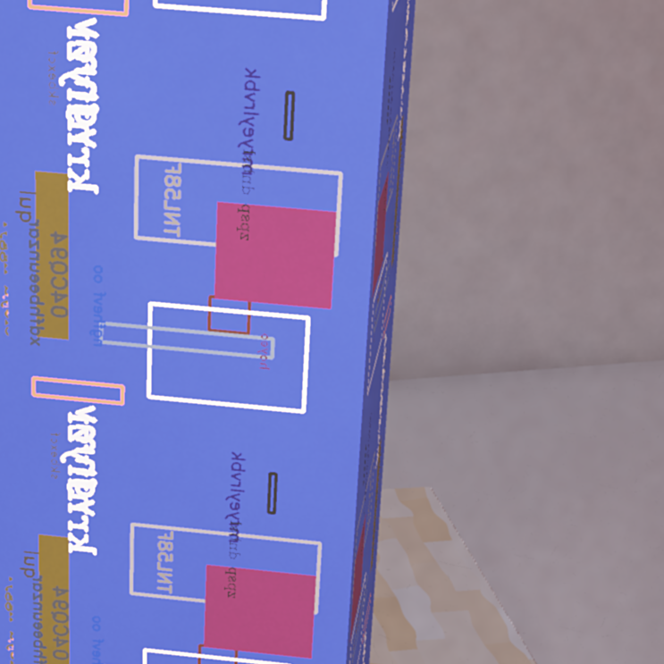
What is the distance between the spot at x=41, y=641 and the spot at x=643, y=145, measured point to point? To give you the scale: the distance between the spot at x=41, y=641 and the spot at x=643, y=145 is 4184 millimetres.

4184 millimetres.

